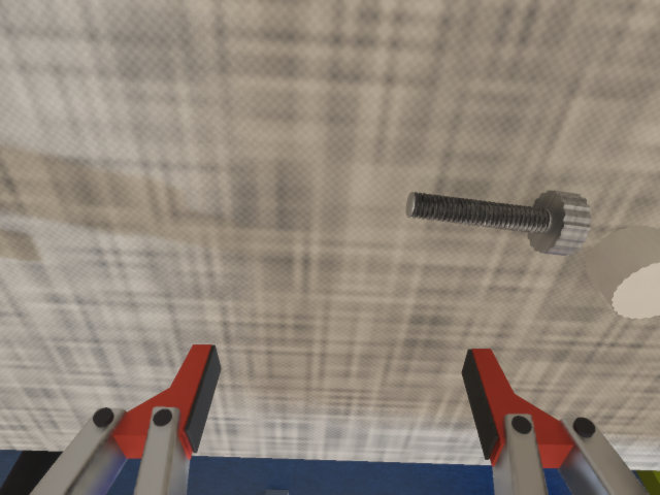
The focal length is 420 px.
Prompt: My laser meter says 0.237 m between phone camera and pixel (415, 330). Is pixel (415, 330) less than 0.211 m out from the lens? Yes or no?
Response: no

